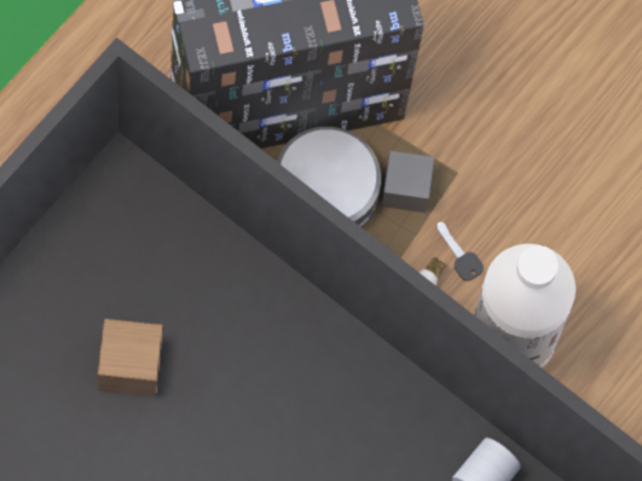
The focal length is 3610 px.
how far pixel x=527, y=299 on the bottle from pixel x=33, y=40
1.17 m.

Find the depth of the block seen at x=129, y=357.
2.8 m.

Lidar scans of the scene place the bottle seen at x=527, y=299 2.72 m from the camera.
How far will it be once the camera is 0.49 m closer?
2.23 m.

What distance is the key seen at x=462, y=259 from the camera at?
2.88 m.

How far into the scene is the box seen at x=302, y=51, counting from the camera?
2.72 m.

